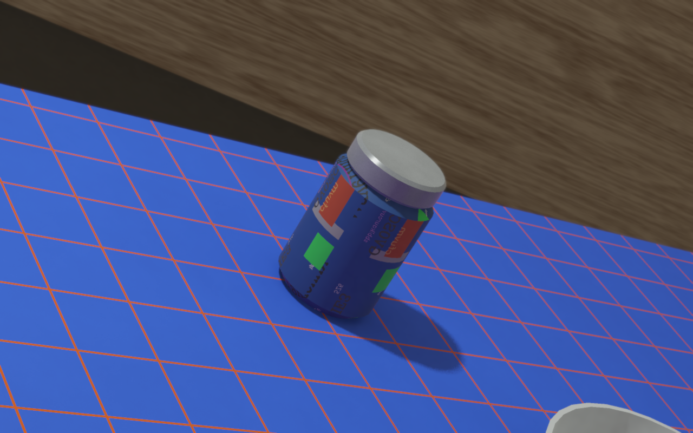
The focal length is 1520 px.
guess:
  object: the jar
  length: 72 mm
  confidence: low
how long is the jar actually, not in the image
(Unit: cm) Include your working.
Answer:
Distance from the camera ≈ 84.7 cm
Edges: (312, 307), (411, 144)
Size in the image = √((411 − 312)² + (307 − 144)²) = 191 px
Real size = distance from the camera × size in the image / focal length = 84.7 × 191 / 1520 = 10.6 cm
